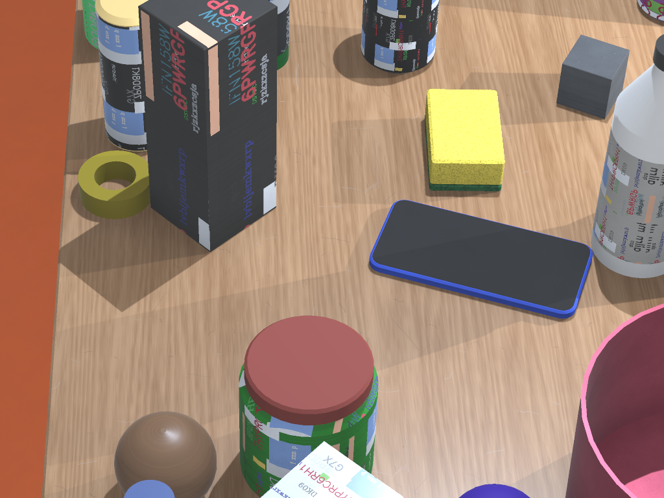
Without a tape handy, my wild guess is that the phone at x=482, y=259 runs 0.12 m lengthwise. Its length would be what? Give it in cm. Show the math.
Distance ≈ 135.7 cm
Opposite edges: (380, 232), (584, 284)
Size in pixels = √((584 − 380)² + (284 − 232)²) = 211 px
Focal length ≈ 1820 px
Physical size = distance × size in pixels ÷ focal length = 135.7 × 211 ÷ 1820 = 15.7 cm
